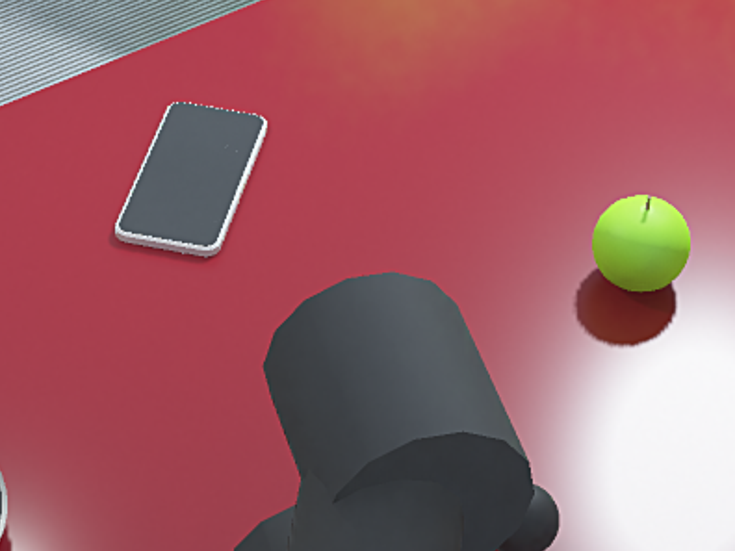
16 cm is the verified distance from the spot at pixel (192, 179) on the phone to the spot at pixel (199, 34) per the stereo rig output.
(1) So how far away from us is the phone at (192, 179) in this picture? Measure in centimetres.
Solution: The depth is 155.4 cm.
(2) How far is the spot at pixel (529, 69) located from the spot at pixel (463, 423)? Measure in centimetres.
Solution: It comes to 66.7 cm.
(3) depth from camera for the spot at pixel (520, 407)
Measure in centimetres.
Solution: It's 143.1 cm away.
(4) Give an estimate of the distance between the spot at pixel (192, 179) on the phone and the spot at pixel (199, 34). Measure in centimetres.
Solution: 16 cm, as you mentioned.
